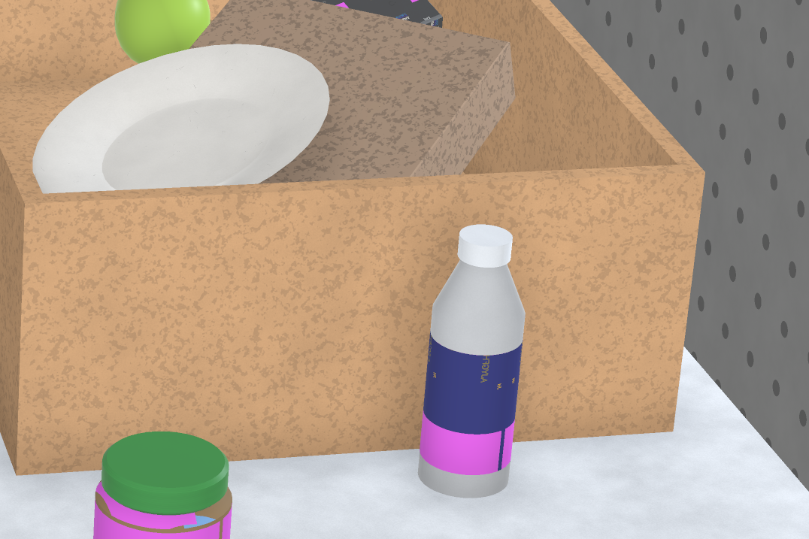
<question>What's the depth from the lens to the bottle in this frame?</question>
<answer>Around 1.86 m</answer>
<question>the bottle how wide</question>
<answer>Around 0.05 m</answer>
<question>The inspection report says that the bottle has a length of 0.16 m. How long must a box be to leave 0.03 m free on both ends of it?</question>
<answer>0.22 m</answer>
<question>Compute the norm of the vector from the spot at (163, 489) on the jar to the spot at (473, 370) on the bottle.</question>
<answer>Around 0.34 m</answer>
